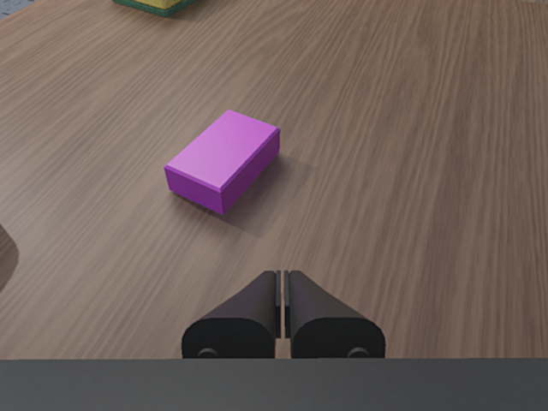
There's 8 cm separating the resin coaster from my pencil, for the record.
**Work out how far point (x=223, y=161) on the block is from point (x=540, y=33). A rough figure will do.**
31 cm

